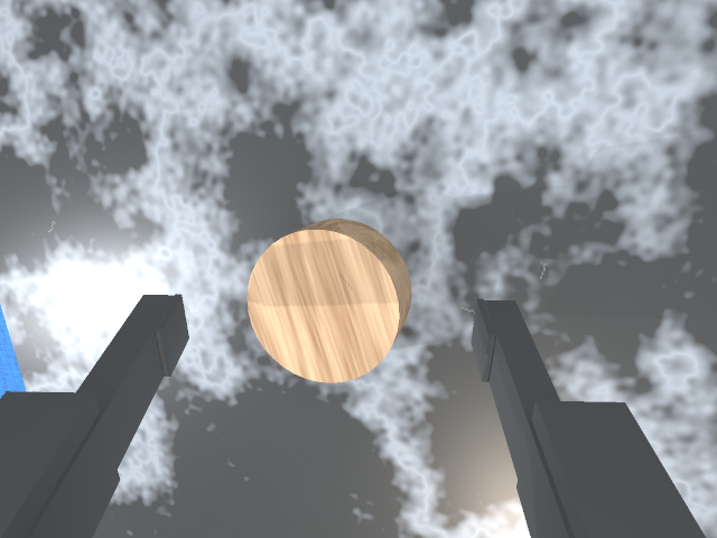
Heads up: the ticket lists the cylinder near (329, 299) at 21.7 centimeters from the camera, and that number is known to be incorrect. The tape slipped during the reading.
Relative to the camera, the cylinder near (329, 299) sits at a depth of 17.4 centimeters.
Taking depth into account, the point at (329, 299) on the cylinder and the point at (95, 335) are 12.1 centimeters apart.
